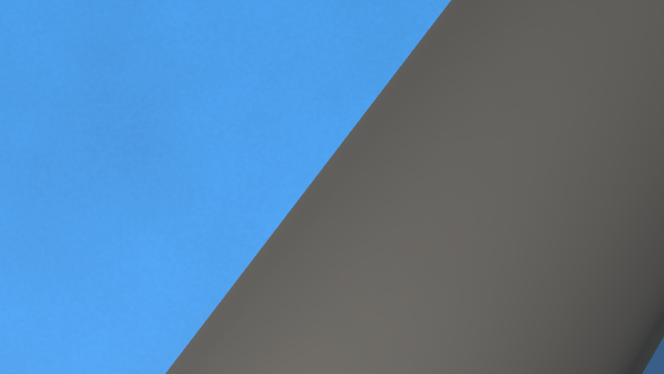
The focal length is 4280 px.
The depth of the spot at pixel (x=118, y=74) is 76.8 centimetres.
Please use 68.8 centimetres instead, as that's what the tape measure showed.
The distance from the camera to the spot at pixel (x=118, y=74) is 68.8 centimetres.
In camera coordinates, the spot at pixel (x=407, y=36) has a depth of 68.9 centimetres.
